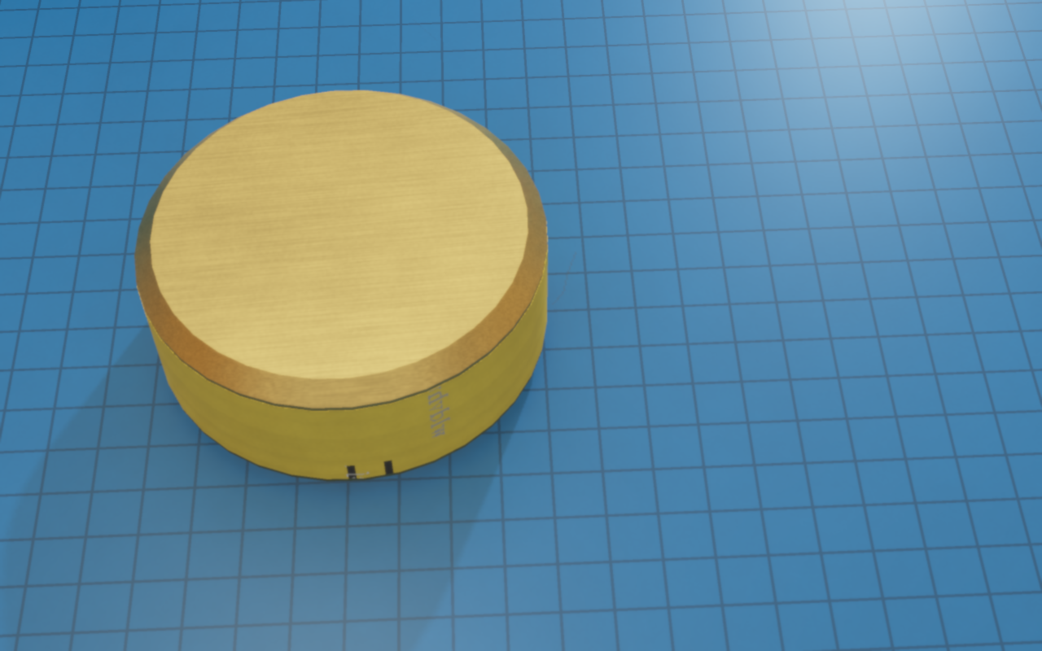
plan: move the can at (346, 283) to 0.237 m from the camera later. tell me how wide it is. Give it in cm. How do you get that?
Distance ≈ 31.5 cm
Endpoints: (137, 285), (546, 285)
Apparent size = 546 - 137 = 409 px
Focal length ≈ 1560 px
Real size = distance × apparent size / focal length = 31.5 × 409 / 1560 = 8.3 cm
